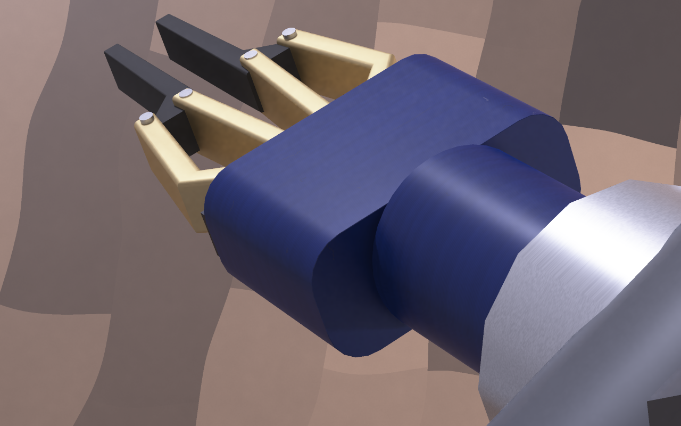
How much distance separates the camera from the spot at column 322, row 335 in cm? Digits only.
72
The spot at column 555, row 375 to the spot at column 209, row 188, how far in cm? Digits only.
18.7
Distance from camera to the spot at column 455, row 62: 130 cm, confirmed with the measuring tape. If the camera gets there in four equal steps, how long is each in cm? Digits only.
32.5
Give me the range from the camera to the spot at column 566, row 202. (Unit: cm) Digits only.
69.5
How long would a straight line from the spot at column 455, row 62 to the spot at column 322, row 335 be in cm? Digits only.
57.4
